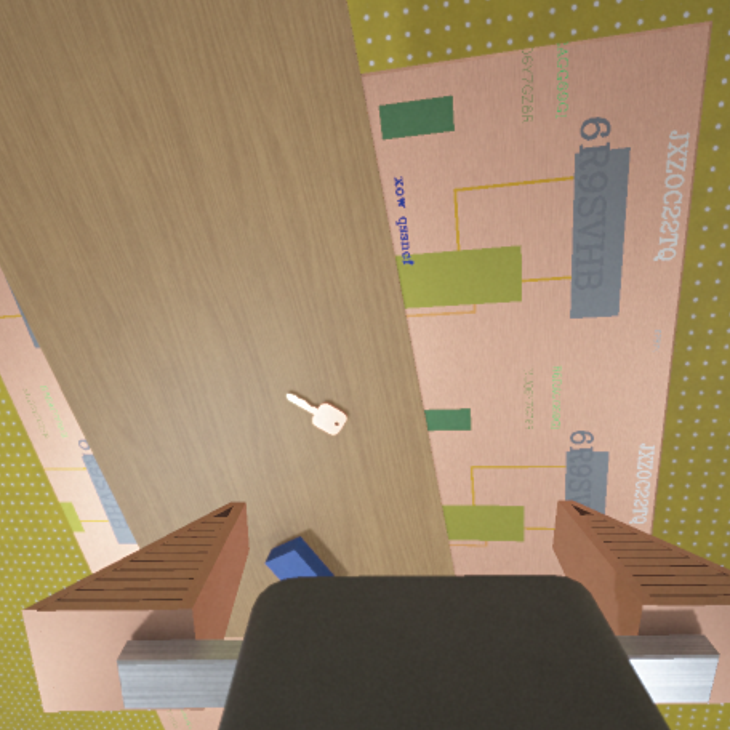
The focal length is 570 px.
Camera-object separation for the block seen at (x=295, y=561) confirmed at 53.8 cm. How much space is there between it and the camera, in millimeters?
538 millimetres
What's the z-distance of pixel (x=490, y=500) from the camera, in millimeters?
491 millimetres
